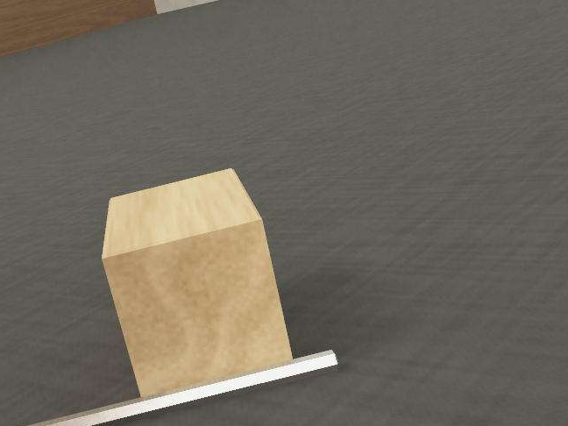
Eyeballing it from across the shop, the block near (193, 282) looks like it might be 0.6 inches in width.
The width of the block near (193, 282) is 1.6 inches.
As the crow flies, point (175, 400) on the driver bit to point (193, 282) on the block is 1.2 inches.
